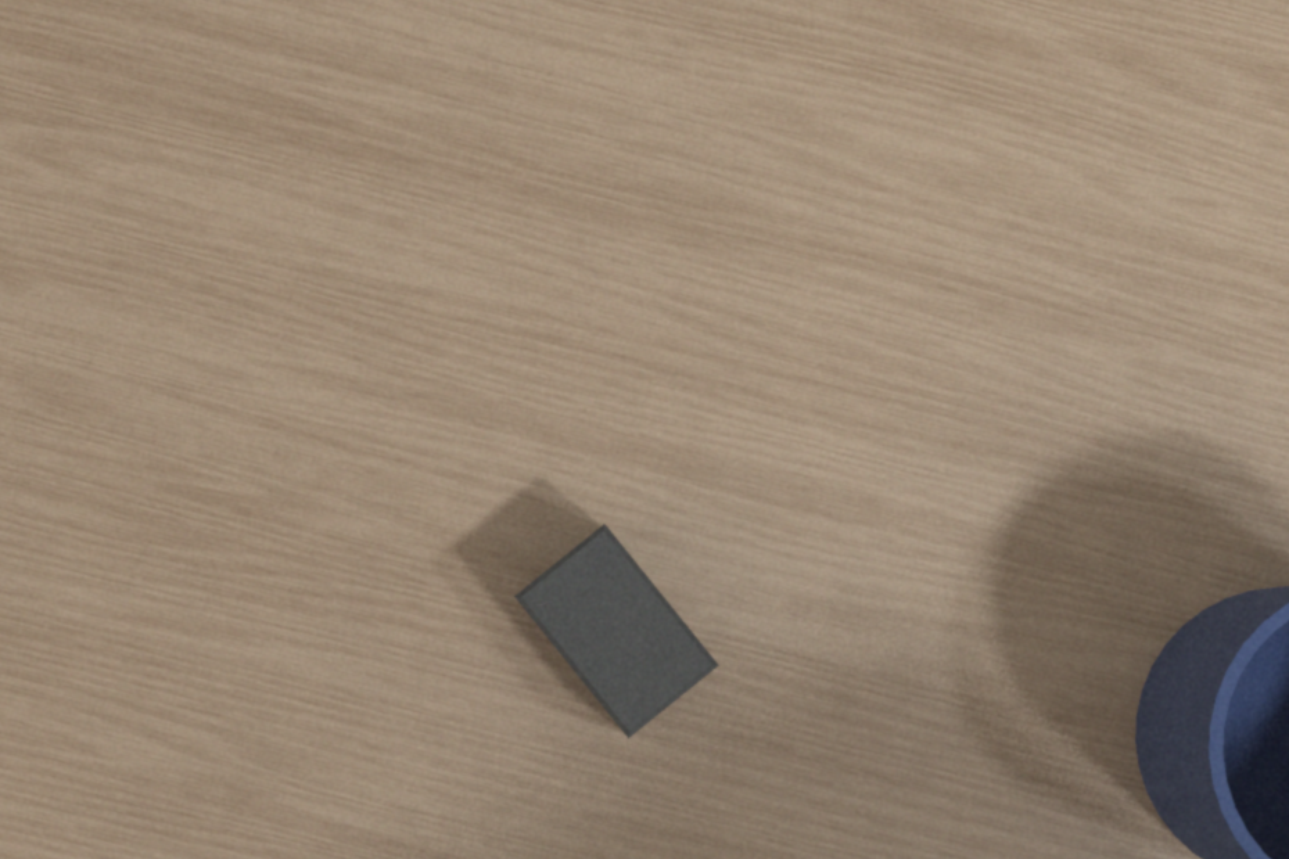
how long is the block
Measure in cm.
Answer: about 4.2 cm
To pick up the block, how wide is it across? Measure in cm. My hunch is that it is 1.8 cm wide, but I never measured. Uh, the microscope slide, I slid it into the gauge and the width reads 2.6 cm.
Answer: about 2.7 cm
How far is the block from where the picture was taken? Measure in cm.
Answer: about 69 cm
